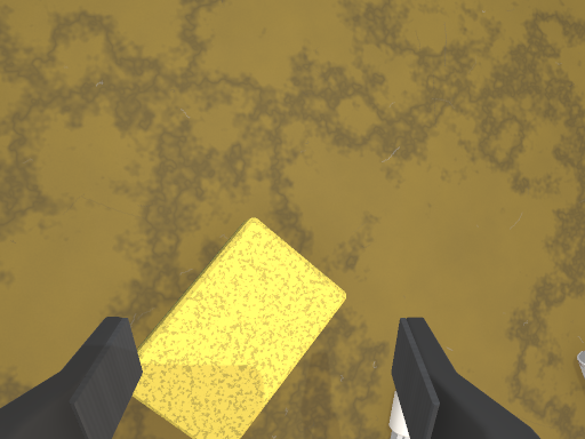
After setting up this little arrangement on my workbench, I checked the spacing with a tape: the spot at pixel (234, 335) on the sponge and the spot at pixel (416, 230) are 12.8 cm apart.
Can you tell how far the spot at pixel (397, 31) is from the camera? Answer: 21.9 cm
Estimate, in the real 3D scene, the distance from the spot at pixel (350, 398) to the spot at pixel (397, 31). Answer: 22.5 cm
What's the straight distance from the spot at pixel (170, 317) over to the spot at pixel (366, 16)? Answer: 20.3 cm
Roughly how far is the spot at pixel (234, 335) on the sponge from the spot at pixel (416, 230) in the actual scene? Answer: 12.8 cm
